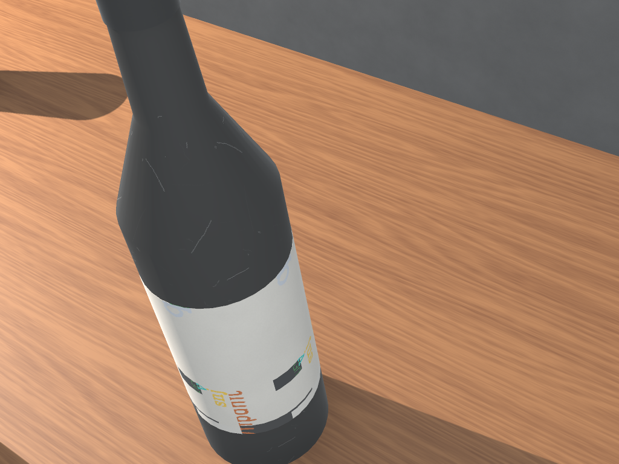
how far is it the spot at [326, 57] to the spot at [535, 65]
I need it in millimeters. roughly 294 mm
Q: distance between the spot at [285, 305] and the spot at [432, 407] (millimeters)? roughly 145 mm
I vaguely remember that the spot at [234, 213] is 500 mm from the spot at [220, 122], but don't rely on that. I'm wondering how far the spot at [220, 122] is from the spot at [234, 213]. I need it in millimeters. roughly 38 mm
